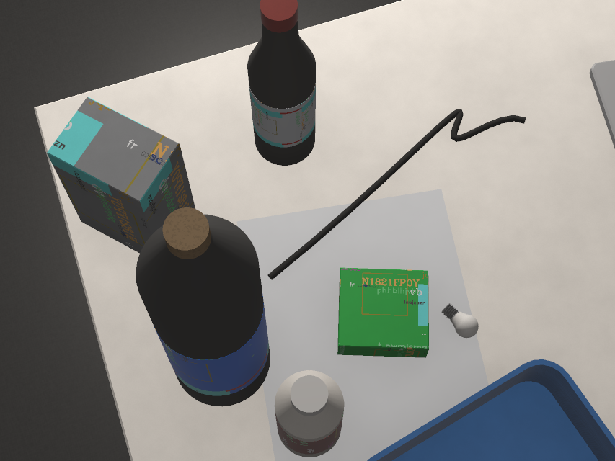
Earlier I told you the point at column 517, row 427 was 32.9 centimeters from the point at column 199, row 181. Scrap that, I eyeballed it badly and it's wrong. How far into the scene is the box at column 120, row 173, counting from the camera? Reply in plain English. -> About 88.9 centimeters.
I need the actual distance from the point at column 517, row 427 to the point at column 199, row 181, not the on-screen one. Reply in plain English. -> 37.9 centimeters
